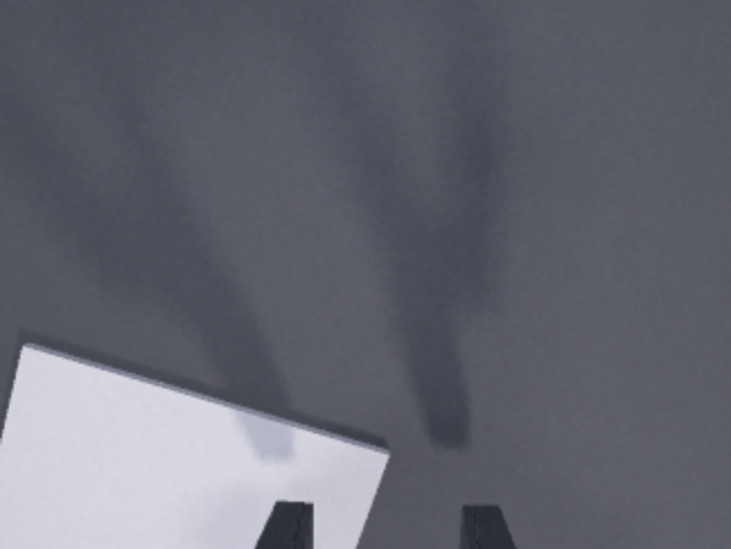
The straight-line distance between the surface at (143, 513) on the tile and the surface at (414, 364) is 80 millimetres.
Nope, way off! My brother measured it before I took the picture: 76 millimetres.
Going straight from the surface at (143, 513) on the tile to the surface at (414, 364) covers 76 millimetres.
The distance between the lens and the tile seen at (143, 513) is 170 millimetres.
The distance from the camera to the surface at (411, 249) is 153 millimetres.
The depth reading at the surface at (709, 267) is 150 millimetres.
